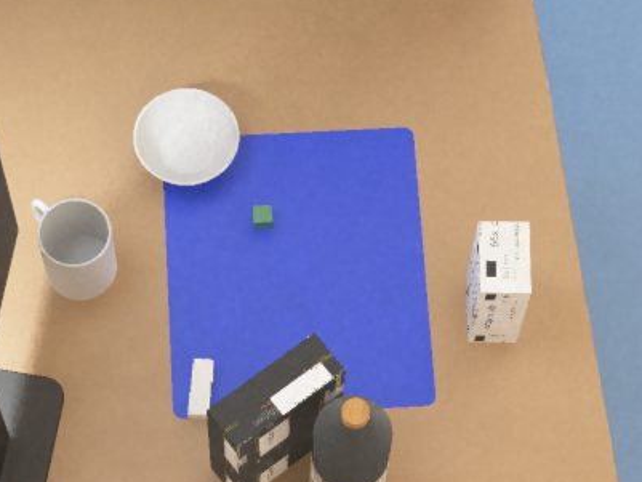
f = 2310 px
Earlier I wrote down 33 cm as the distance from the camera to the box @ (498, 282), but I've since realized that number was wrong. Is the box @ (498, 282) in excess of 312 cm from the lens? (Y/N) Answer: N.
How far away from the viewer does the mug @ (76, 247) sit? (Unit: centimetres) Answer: About 287 cm.
